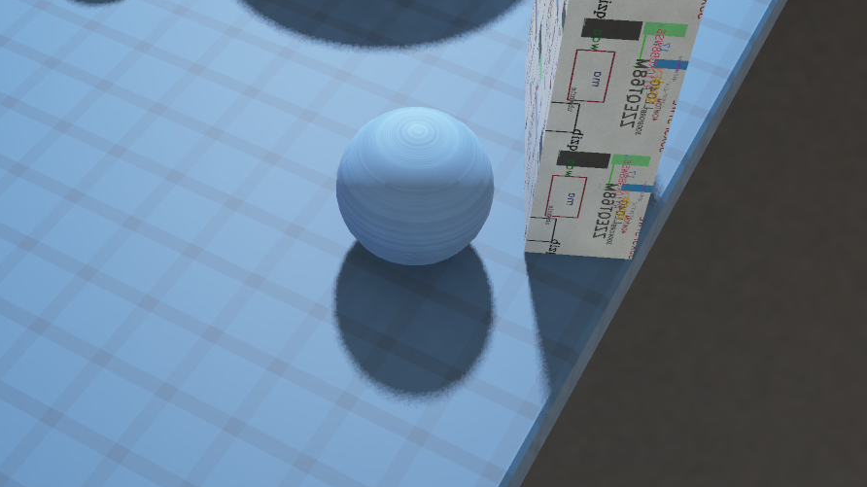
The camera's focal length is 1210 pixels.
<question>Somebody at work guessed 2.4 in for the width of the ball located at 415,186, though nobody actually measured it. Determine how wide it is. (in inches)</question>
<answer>Approx. 2 in.</answer>
